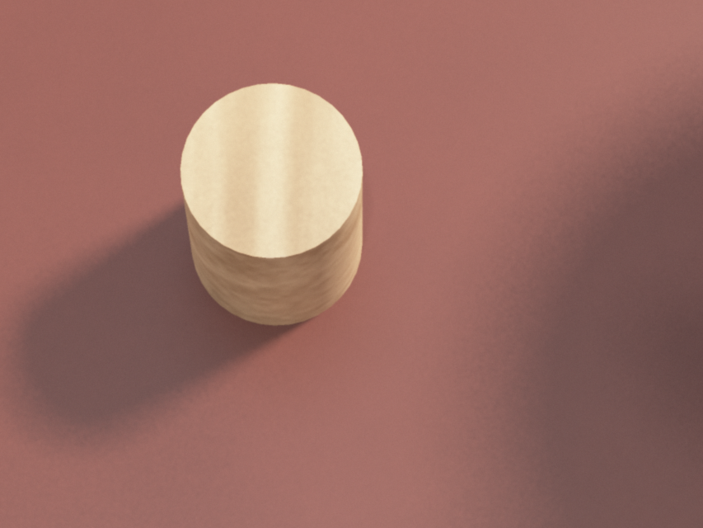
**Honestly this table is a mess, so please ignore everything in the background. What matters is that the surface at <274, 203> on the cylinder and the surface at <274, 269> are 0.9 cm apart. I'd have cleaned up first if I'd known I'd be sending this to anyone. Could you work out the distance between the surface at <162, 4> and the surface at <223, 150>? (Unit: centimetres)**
4.7

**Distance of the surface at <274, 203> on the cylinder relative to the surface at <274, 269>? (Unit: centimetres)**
0.9

